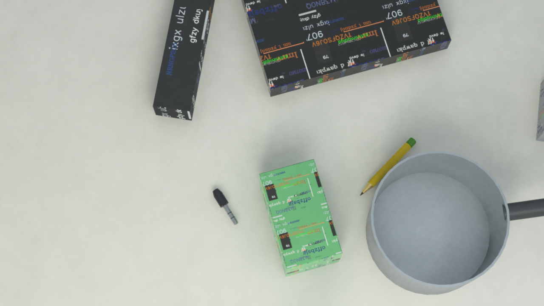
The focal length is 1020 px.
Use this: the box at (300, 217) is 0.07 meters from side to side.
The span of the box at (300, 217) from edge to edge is 0.07 meters.
